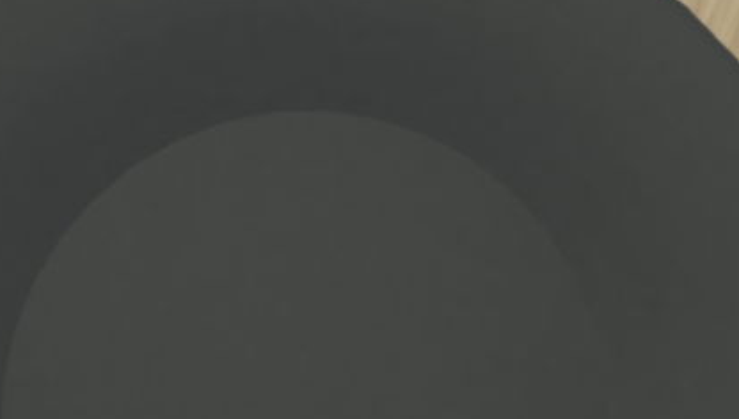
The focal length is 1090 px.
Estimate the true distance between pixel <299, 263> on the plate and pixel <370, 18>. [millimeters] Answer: 43
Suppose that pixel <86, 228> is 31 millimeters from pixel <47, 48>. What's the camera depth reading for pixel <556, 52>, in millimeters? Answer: 181
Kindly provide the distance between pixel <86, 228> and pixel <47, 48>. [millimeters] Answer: 31
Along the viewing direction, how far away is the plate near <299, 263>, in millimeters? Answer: 186
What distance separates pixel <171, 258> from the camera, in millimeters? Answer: 186
